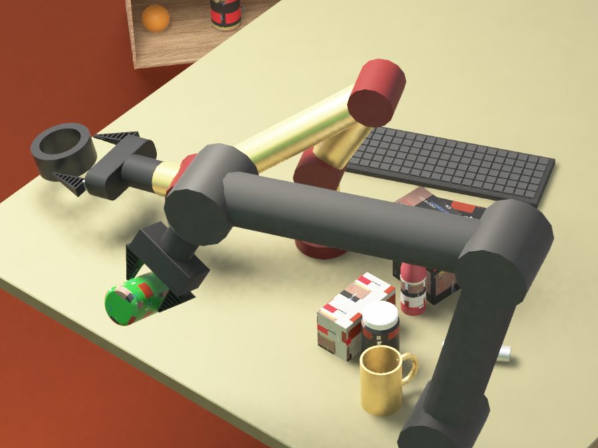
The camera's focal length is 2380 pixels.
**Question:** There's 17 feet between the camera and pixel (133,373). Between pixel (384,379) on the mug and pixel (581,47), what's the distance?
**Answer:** approximately 3 feet

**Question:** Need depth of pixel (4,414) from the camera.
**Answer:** approximately 17 feet

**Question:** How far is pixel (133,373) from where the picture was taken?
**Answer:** 17 feet

